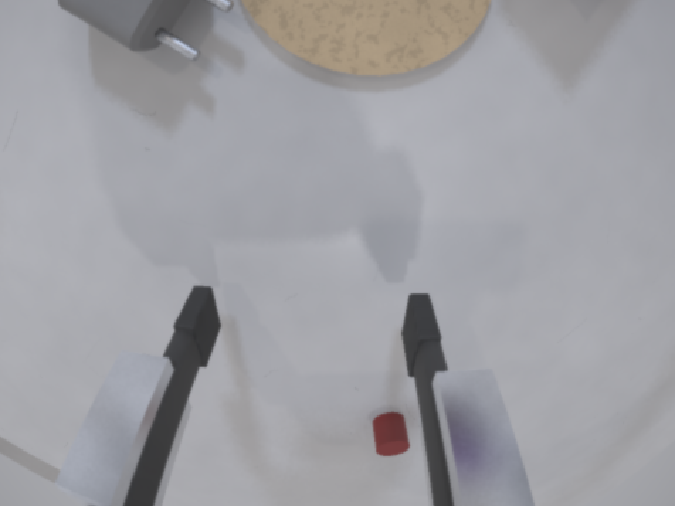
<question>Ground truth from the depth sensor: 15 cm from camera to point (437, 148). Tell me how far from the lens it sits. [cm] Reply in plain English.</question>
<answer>It's 15 cm away.</answer>
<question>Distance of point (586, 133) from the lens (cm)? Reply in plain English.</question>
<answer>It's 14.7 cm away.</answer>
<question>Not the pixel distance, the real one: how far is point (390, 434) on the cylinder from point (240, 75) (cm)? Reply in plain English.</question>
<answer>24.6 cm</answer>
